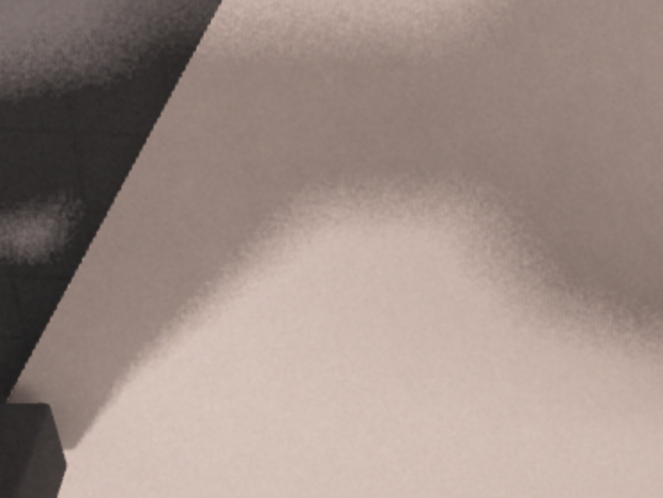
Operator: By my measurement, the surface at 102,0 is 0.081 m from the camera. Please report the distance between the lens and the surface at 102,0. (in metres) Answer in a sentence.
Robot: I'll go with the given 0.081 m.
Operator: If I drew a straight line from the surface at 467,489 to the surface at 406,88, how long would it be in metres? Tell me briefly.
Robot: Straight line: 0.067 m.
